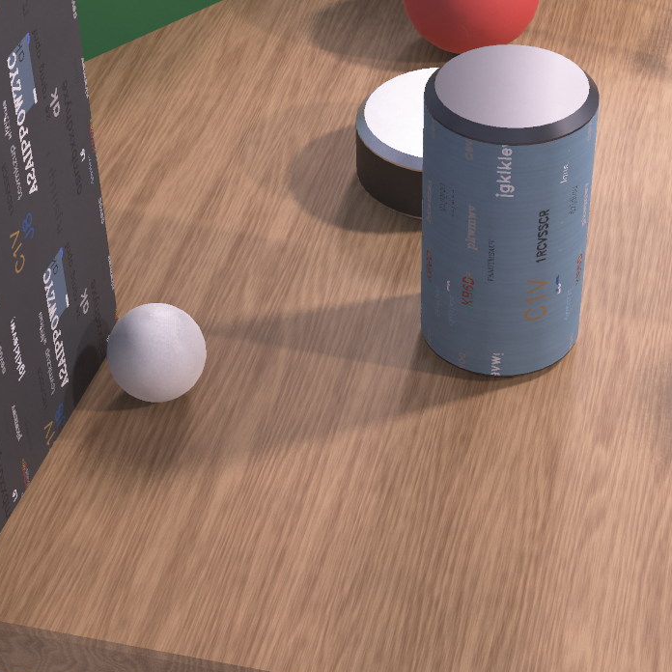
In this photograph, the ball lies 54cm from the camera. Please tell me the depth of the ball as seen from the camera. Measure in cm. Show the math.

Depth ≈ 54.0 cm (from the question)
No estimate is needed, so the answer is 54.0 cm.
